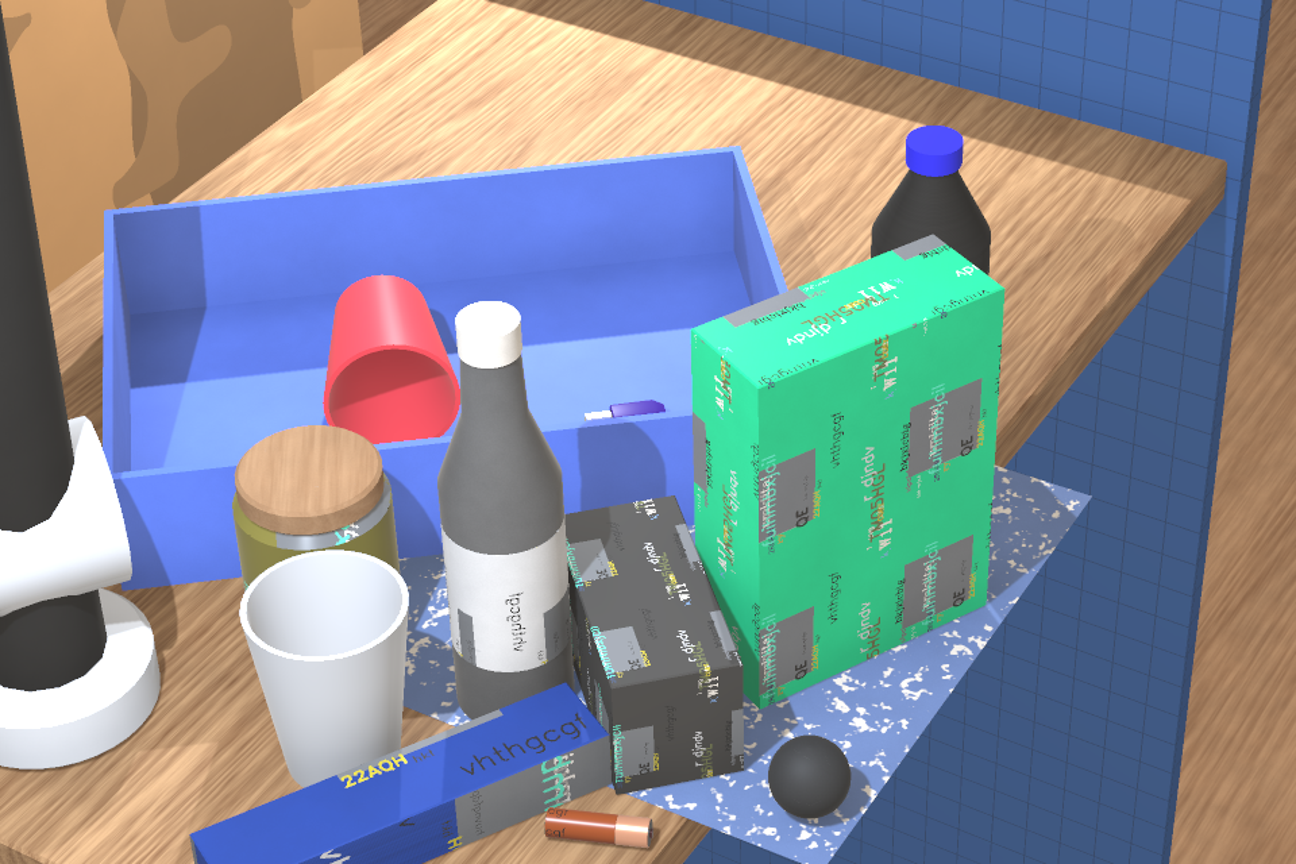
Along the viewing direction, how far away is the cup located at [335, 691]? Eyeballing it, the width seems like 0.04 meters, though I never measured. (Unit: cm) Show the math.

Actual size ≈ 7.3 cm
Opposite edges: (260, 684), (406, 637)
Apparent size = √((406 − 260)² + (684 − 637)²) = 153 px
Focal length ≈ 2860 px
Distance from the camera = focal length × actual size ÷ apparent size = 2860 × 7.3 ÷ 153 = 136.5 cm
